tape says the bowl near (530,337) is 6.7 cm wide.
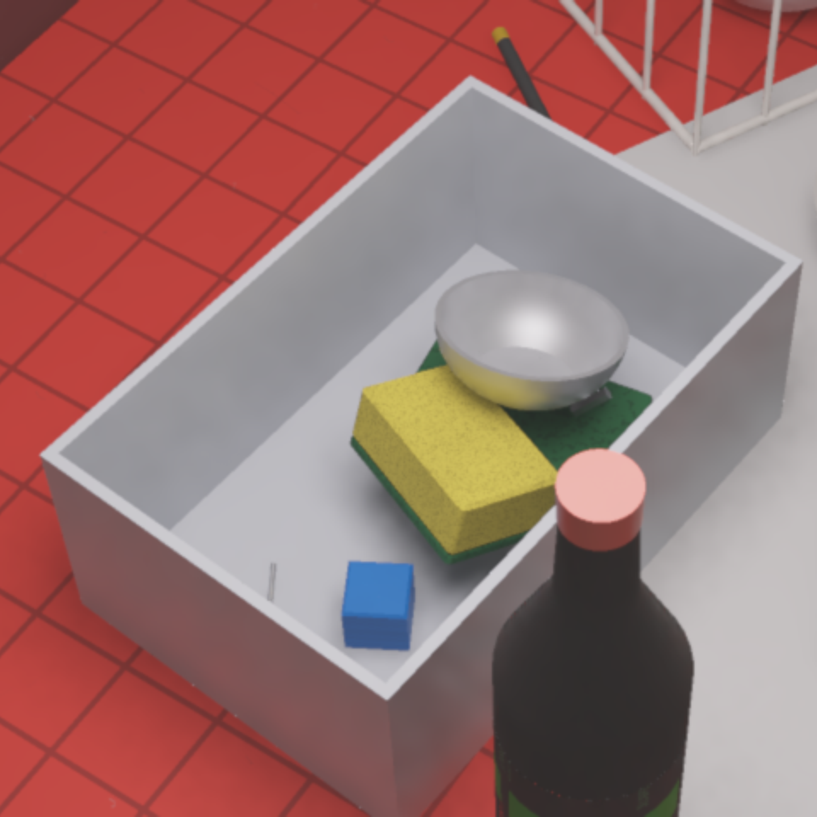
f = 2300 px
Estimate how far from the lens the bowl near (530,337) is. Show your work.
Actual size = 6.7 cm (from the question)
Endpoints: (438, 340), (627, 340)
Size in pixels = 627 - 438 = 189 px
Depth = focal length * actual size / size in pixels = 2300 * 6.7 / 189 = 81.5 cm
